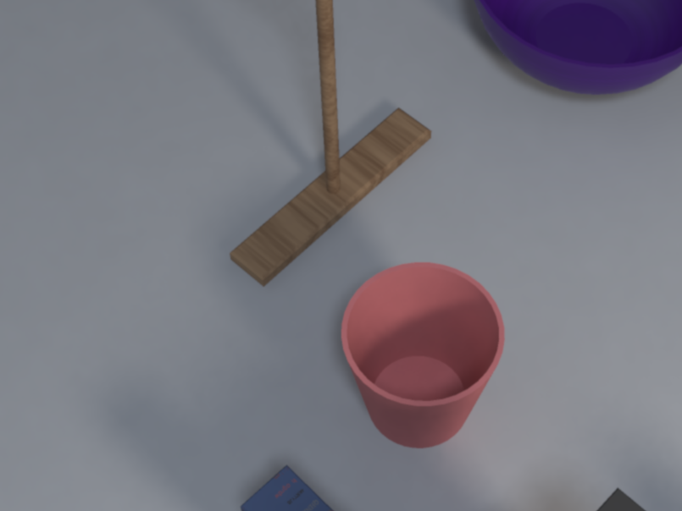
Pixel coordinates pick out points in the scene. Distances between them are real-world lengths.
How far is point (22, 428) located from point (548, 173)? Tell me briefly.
About 374 mm, straight-line.
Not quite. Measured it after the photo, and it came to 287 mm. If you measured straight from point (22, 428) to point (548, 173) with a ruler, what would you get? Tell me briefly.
287 mm
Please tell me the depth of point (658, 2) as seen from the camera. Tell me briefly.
688 mm from the camera.
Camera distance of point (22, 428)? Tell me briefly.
The camera is 577 mm from point (22, 428).
